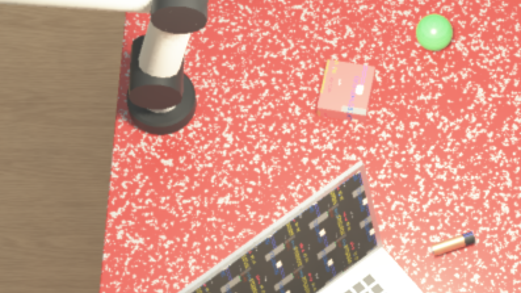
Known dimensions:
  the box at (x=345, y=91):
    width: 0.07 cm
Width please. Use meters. 0.07 cm can't be right. It looks like about 0.07 metres.
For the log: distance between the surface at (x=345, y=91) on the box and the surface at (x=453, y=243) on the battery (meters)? I get 0.29 metres.
